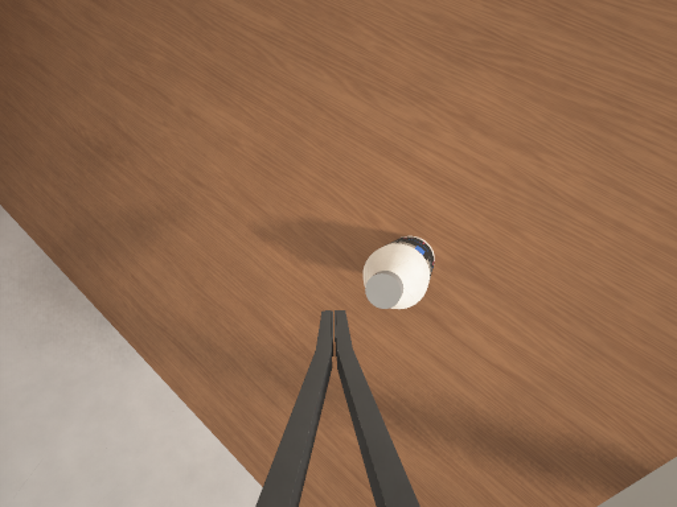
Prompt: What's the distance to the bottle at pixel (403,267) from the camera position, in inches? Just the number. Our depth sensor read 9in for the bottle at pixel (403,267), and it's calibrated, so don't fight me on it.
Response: 9

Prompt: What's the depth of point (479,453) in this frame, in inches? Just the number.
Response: 14

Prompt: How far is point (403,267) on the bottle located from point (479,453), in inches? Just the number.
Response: 12.1

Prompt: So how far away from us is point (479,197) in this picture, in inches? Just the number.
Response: 12.4

